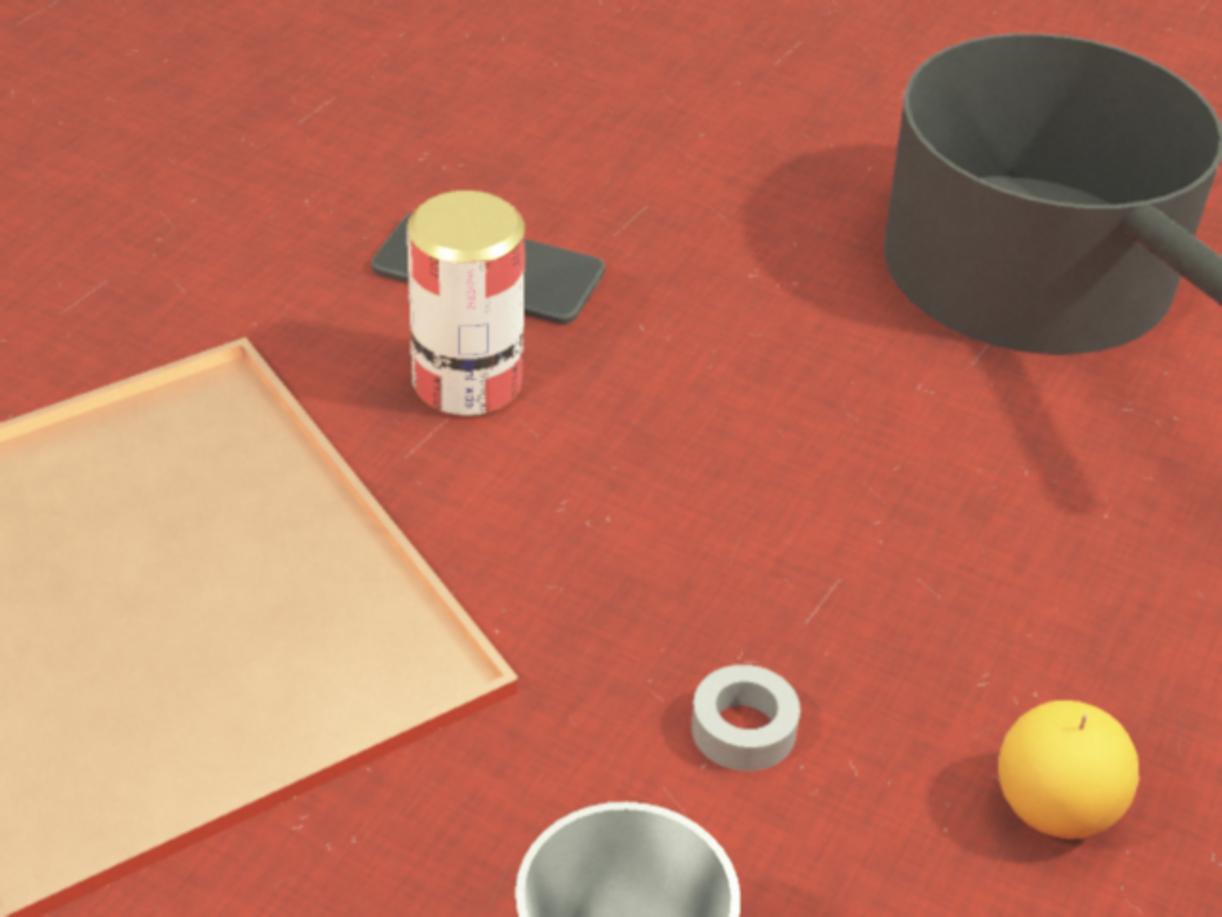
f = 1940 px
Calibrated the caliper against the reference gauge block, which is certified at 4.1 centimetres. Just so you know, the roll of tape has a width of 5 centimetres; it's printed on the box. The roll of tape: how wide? 5 centimetres wide.
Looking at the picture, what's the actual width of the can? 6 centimetres wide.
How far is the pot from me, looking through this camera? It's 128 centimetres away.
